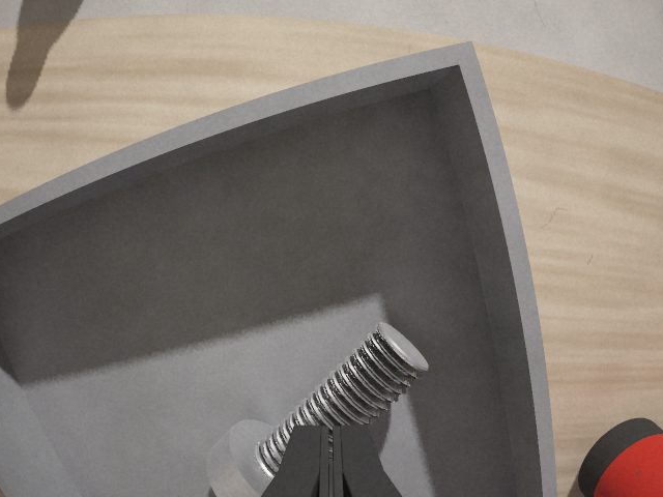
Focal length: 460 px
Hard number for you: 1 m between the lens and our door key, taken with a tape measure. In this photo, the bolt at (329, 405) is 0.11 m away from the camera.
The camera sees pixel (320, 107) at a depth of 0.1 m.
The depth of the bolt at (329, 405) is 0.11 m.
